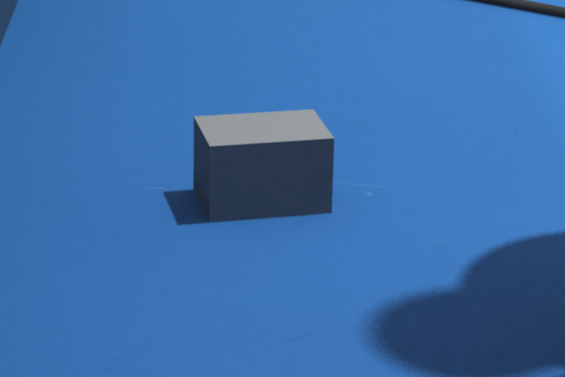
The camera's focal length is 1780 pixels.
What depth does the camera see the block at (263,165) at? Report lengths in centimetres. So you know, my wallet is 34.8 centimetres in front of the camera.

The camera is separated from the block at (263,165) by 39.5 centimetres.

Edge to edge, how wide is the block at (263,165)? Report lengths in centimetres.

For the block at (263,165), the width is 3.2 centimetres.

